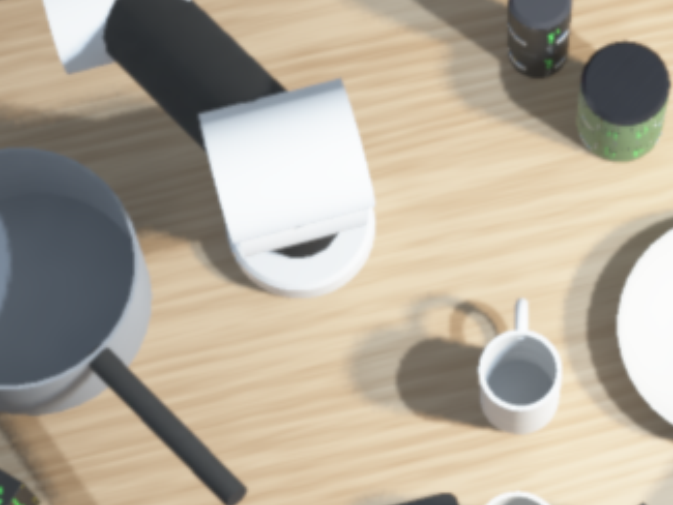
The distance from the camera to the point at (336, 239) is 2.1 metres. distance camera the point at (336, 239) 2.1 metres.
